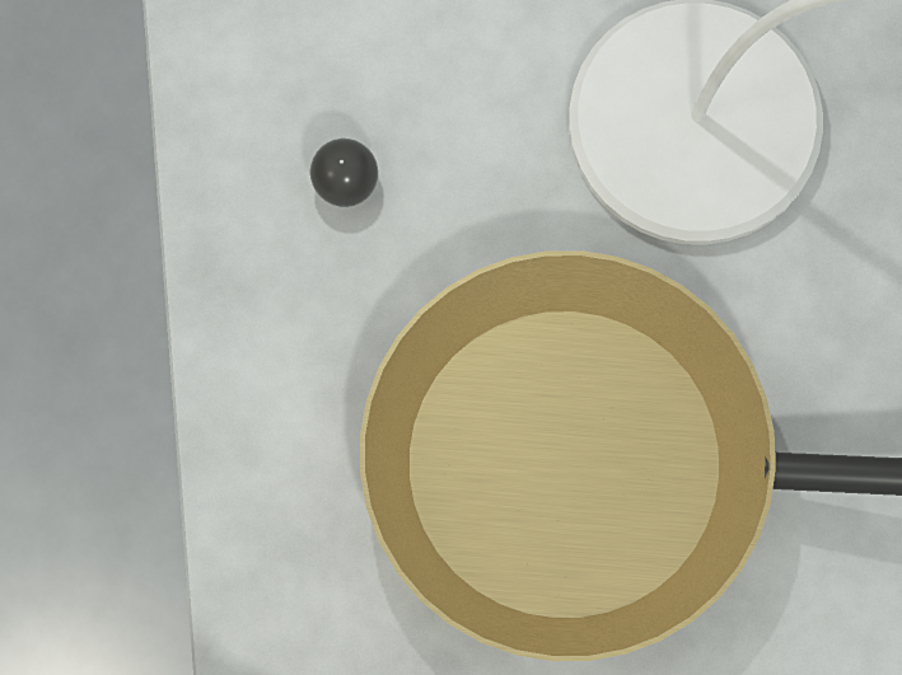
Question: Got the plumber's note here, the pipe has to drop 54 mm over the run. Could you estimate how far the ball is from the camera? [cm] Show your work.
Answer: Real size ≈ 3.9 cm
Opposite edges: (311, 172), (377, 172)
Size in the image = 377 - 311 = 66 px
Focal length ≈ 1730 px
Depth = focal length × real size / size in the image = 1730 × 3.9 / 66 = 102.2 cm
